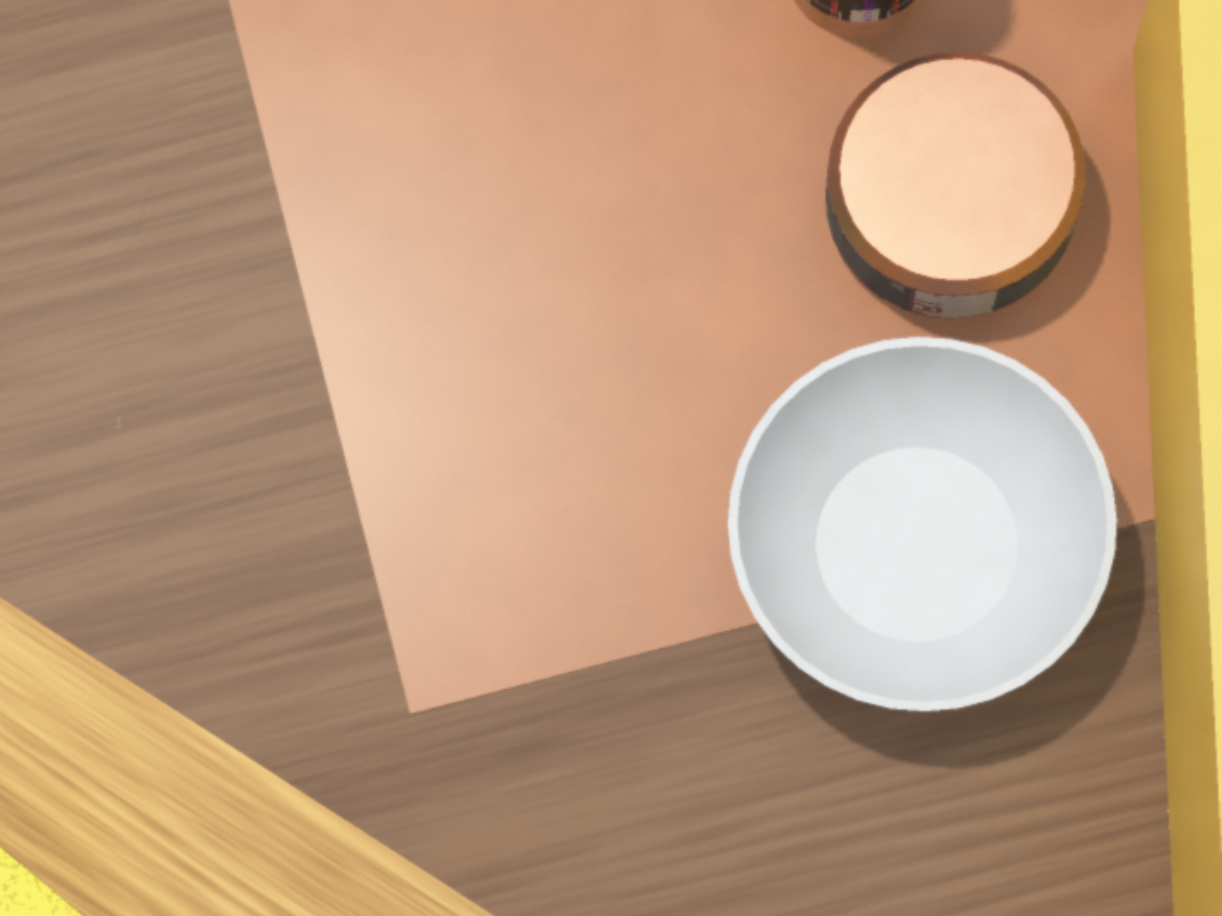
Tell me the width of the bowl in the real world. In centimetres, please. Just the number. 12
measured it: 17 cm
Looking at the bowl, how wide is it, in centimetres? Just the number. 17
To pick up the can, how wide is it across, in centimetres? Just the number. 12
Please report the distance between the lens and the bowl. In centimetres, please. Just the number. 166
